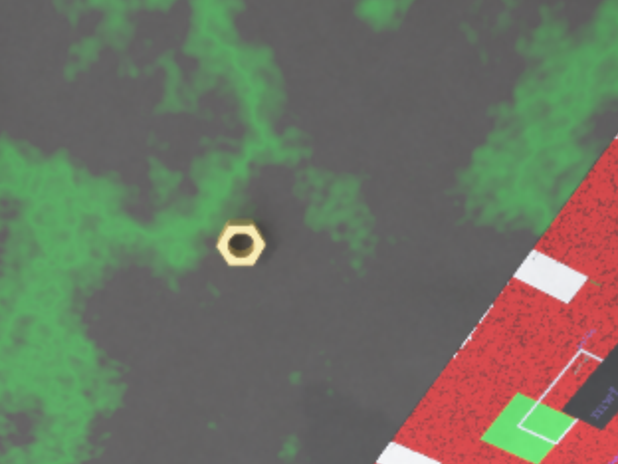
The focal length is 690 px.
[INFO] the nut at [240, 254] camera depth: 21.8 cm
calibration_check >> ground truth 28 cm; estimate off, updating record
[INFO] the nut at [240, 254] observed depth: 28 cm
